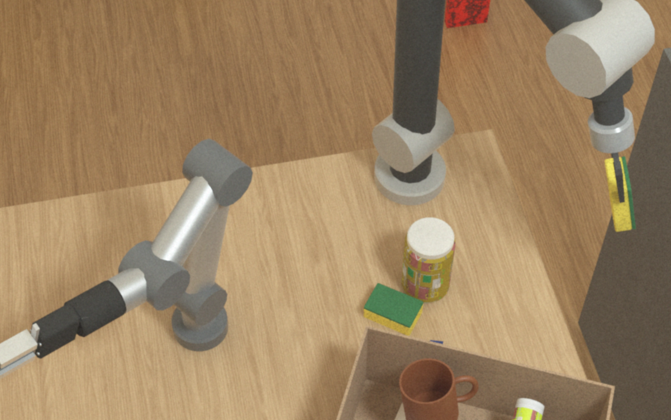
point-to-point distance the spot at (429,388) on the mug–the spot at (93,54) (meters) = 2.14
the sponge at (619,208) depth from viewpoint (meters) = 1.86
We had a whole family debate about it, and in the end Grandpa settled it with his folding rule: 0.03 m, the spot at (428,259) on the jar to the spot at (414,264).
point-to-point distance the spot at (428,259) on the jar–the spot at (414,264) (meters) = 0.03
